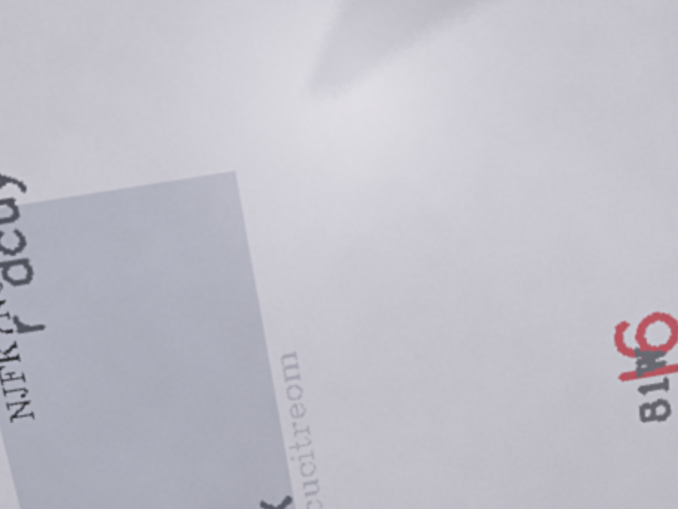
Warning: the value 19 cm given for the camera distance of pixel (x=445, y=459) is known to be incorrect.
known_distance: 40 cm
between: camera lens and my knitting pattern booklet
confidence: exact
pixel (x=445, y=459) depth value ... 17 cm
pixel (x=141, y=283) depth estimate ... 16 cm
